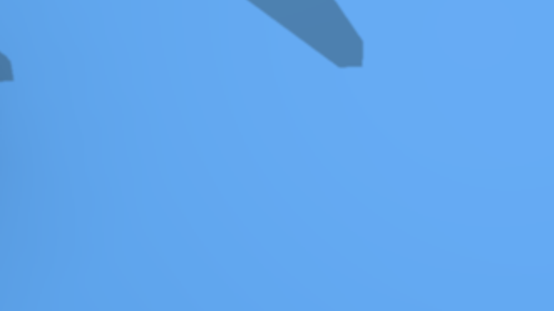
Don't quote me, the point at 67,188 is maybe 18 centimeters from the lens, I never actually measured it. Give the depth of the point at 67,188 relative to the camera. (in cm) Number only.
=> 21
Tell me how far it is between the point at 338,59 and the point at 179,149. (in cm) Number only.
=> 4
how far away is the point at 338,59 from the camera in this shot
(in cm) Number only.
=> 19
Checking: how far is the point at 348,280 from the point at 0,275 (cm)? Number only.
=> 9
